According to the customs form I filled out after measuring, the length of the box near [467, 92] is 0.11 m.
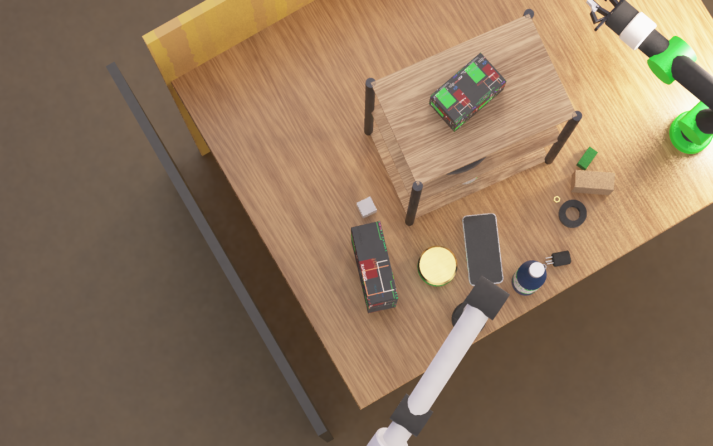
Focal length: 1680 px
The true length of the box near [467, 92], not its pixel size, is 0.11 m.
